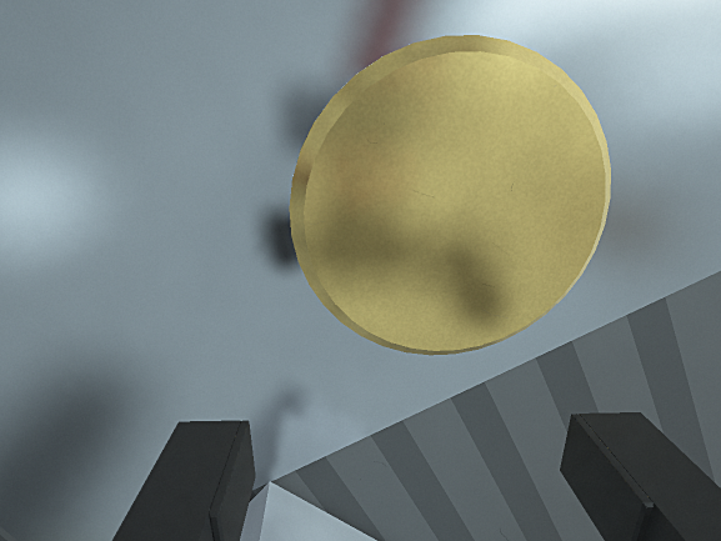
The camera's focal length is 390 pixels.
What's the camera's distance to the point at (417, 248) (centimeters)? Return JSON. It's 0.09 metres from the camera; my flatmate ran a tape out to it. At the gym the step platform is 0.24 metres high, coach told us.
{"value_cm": 9}

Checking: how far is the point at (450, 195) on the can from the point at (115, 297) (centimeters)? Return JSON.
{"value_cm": 10.7}

